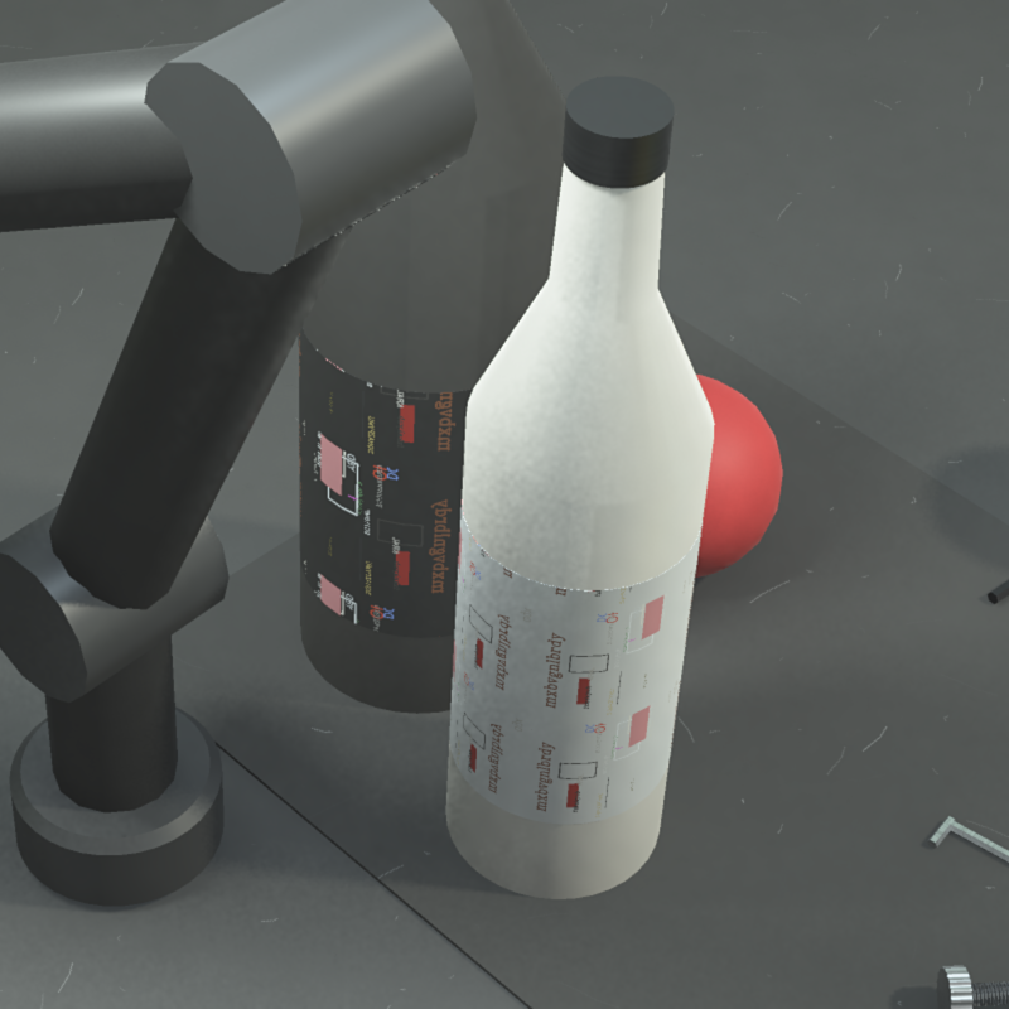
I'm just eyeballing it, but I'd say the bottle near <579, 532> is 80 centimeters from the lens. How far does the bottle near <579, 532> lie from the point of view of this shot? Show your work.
Actual size ≈ 7.4 cm
Edge pixels: (464, 480), (705, 494)
Apparent size = √((705 - 464)² + (494 - 480)²) = 241 px
Focal length ≈ 2630 px
Distance = focal length · actual size / apparent size = 2630 · 7.4 / 241 = 80.8 cm
